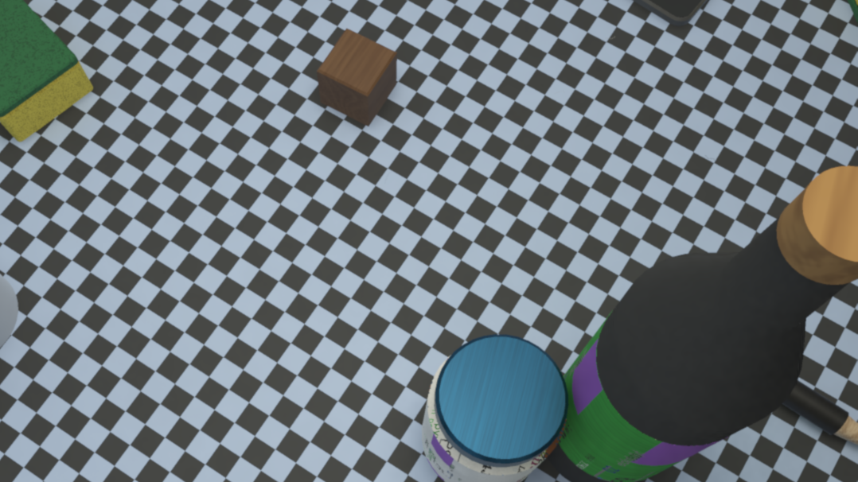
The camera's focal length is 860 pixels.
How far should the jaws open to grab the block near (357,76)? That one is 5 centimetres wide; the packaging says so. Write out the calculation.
Real size = 5.0 cm (given)
So the width is 5.0 cm.
